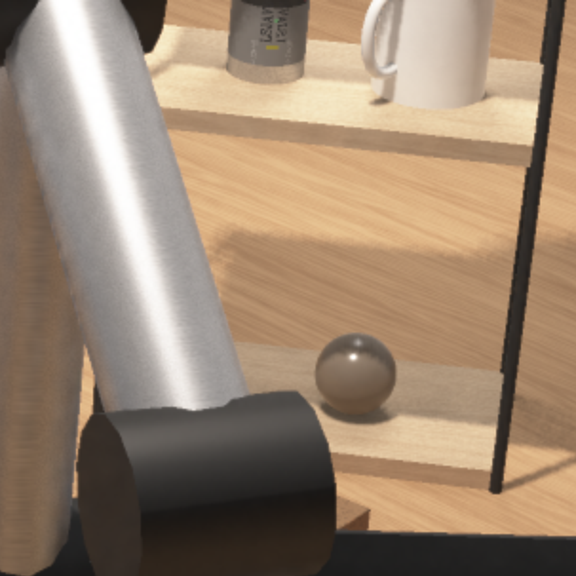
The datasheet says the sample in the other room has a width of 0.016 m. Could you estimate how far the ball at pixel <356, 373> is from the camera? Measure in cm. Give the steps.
Physical span: about 6.6 cm
Edges: (327, 402), (385, 344)
Apparent span = sqrt((385 - 327)^2 + (402 - 344)^2) = 82 px
Focal length: about 2870 px
Distance from the camera = focal length * physical span / apparent span = 2870 * 6.6 / 82 = 231.0 cm
